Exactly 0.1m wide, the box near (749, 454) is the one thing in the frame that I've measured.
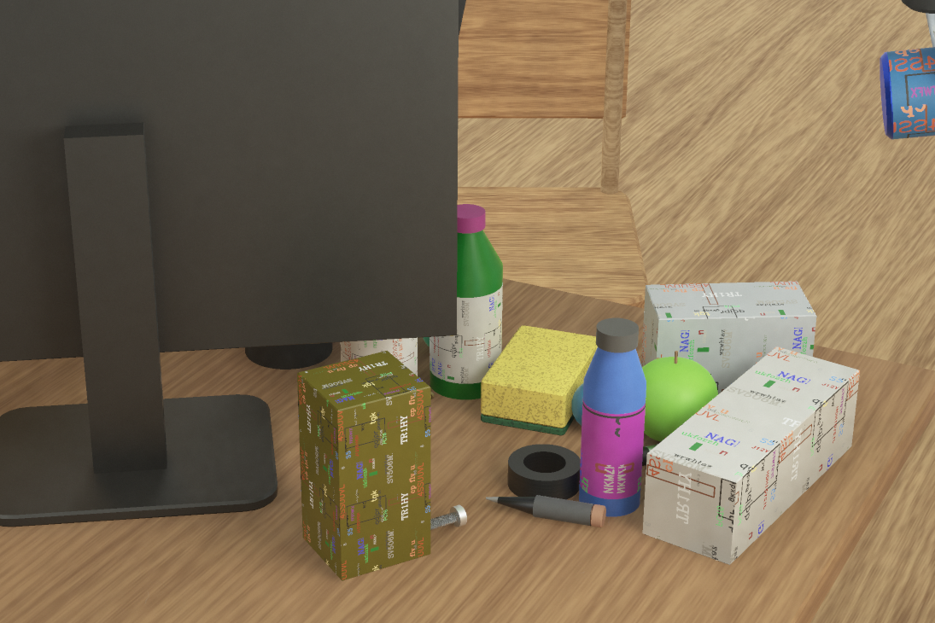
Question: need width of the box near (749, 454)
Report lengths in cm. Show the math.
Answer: Actual size ≈ 10.0 cm (your figure)
Answer: 10.0 cm
